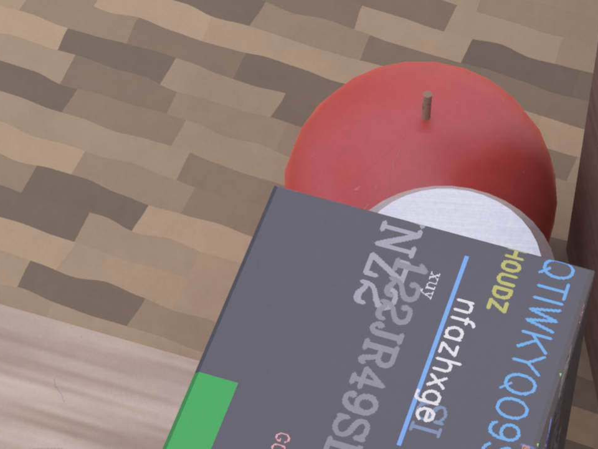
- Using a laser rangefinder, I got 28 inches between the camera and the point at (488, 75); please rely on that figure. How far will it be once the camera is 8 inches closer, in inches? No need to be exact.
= 20
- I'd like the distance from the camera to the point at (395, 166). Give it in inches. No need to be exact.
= 24
